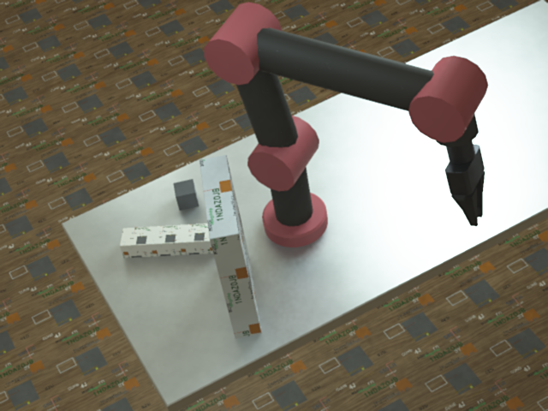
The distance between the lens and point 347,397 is 301cm.
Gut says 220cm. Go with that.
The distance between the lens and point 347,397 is 301cm.
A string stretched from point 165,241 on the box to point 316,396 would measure 92cm.
